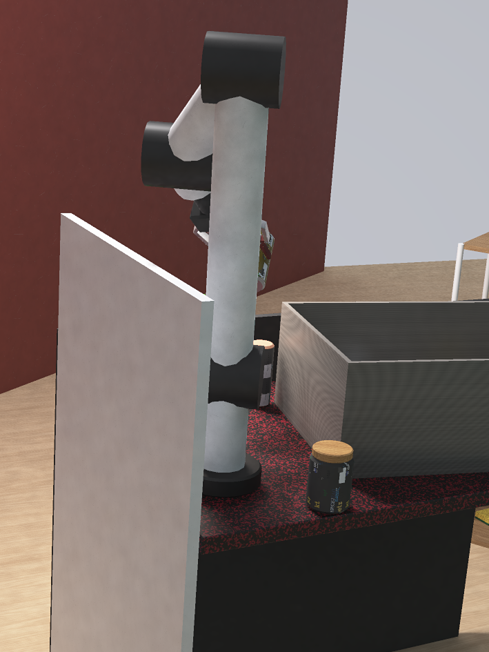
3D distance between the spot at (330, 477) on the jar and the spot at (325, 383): 0.9 ft
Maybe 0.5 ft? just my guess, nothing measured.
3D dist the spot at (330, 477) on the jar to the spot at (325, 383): 0.9 ft
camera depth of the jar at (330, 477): 6.2 ft
